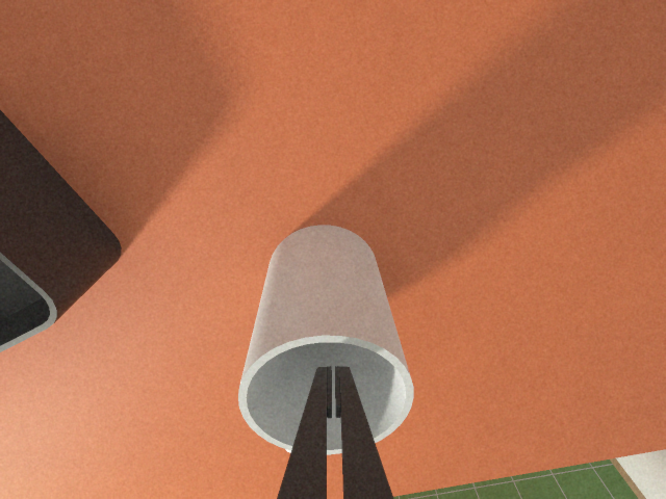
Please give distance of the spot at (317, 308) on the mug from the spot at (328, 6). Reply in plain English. 12.6 centimeters
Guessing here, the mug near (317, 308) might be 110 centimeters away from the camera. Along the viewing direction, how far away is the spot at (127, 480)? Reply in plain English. The depth is 30.1 centimeters.
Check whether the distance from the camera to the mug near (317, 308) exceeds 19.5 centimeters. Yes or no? no
